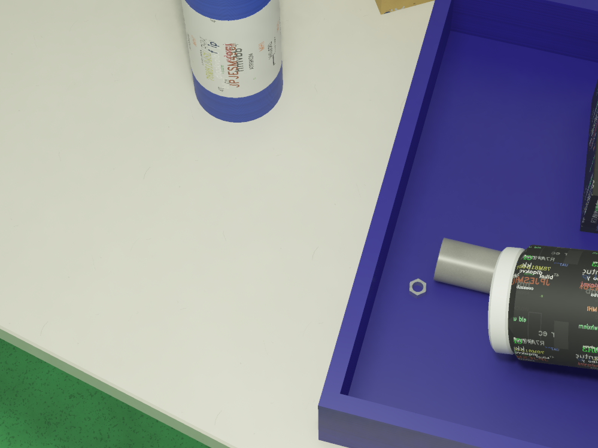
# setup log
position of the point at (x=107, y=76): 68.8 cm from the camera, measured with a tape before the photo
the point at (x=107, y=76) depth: 68.8 cm.
